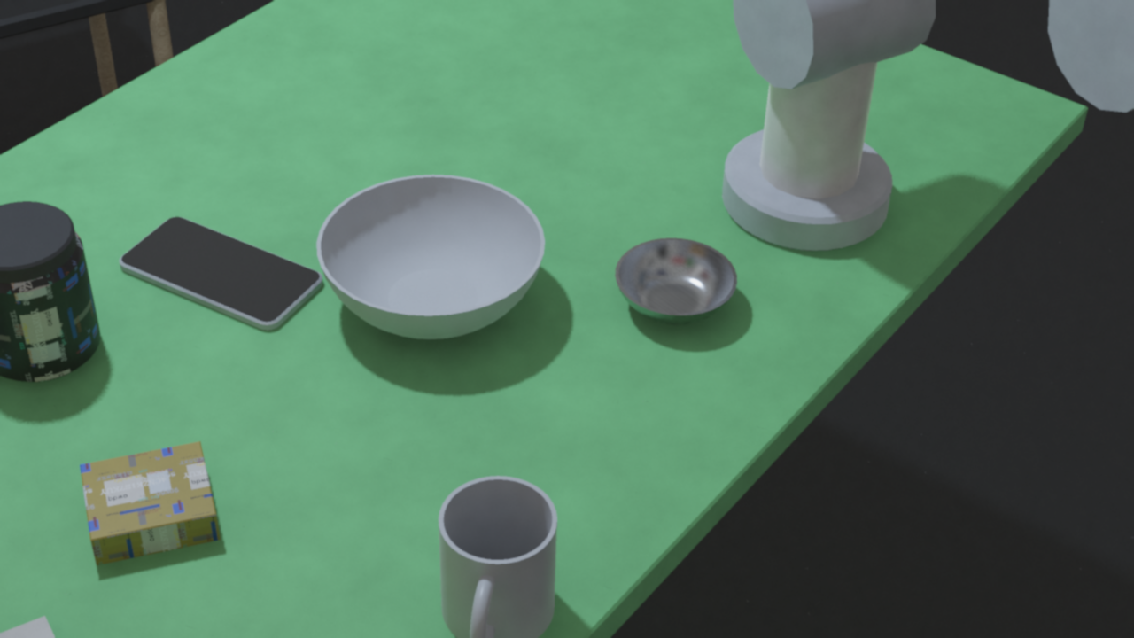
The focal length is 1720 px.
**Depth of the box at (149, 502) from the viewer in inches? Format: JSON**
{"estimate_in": 45.8}

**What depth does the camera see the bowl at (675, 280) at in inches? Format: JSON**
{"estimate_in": 54.8}

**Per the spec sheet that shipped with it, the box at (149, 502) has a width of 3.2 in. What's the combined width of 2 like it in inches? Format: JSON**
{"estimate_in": 6.4}

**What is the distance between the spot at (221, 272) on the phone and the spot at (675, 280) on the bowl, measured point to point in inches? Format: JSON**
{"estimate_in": 14.2}

